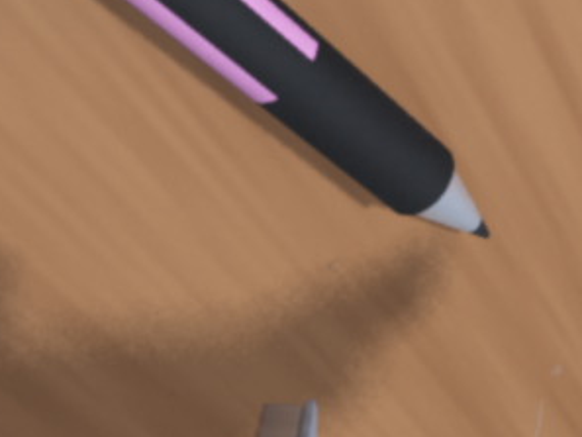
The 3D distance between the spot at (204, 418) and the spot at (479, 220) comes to 0.07 metres.
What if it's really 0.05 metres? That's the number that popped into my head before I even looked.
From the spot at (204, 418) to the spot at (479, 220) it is 0.07 metres.
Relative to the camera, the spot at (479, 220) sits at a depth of 0.21 metres.
